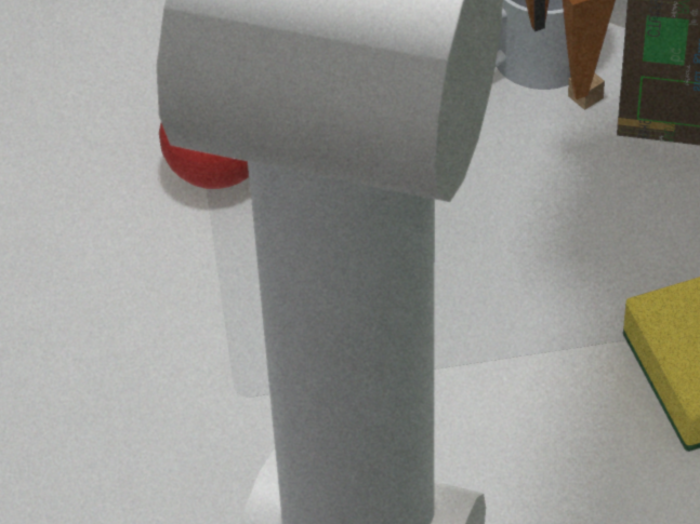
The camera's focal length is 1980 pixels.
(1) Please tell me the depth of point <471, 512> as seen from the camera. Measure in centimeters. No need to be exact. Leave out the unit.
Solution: 96
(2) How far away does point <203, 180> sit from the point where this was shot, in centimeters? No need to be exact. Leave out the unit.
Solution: 137
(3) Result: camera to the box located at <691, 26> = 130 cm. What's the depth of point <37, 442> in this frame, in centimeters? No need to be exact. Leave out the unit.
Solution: 126
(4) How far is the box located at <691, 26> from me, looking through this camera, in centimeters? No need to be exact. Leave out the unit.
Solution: 130
